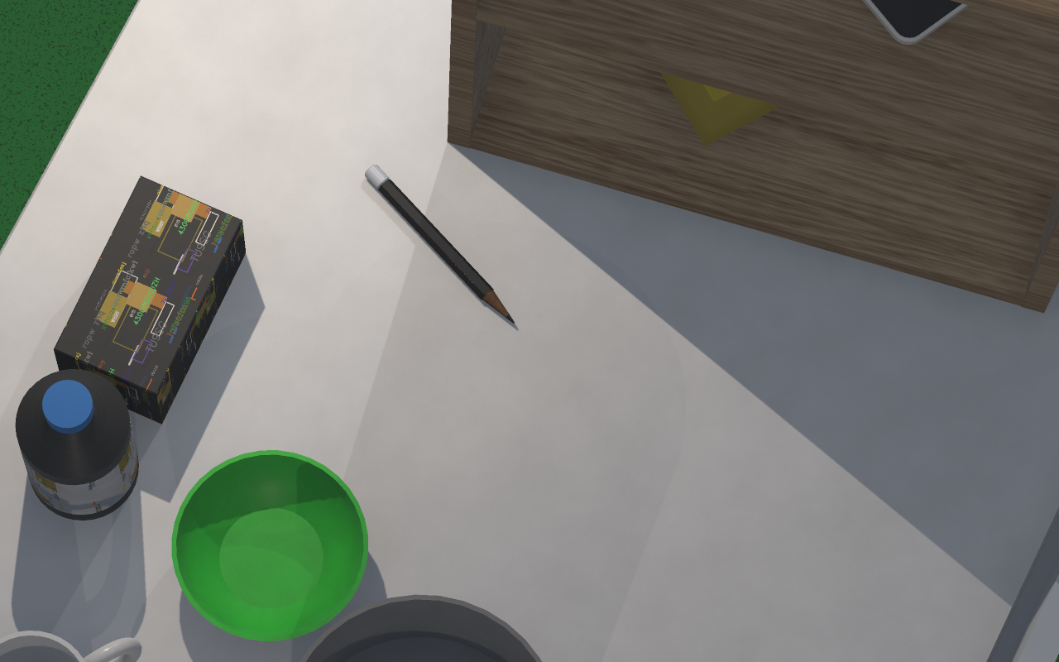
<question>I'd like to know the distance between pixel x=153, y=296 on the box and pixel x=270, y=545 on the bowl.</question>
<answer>About 0.17m.</answer>
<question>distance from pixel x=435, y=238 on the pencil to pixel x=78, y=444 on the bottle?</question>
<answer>About 0.3m.</answer>
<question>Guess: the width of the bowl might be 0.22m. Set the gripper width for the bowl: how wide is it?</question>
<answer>About 0.12m.</answer>
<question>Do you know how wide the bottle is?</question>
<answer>About 0.07m.</answer>
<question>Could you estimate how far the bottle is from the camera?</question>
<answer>About 2.73m.</answer>
